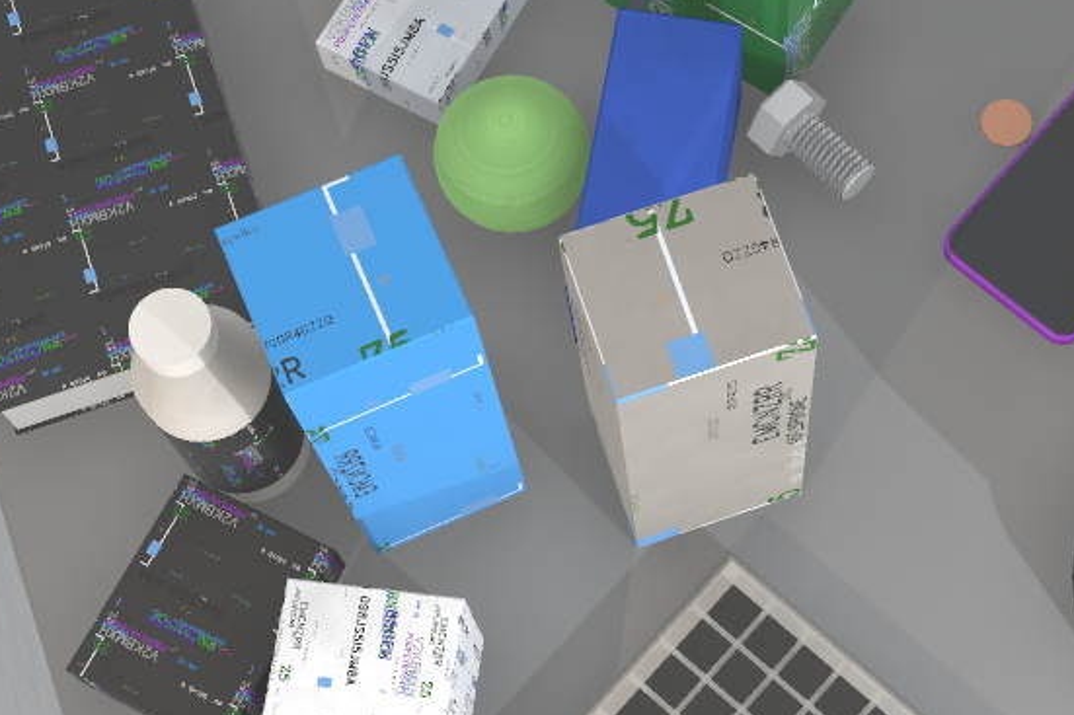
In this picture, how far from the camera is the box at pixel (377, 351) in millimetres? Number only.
762
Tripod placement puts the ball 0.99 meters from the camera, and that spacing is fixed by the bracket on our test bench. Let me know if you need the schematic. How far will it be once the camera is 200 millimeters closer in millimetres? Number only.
790
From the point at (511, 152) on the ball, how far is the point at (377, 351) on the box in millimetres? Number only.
213
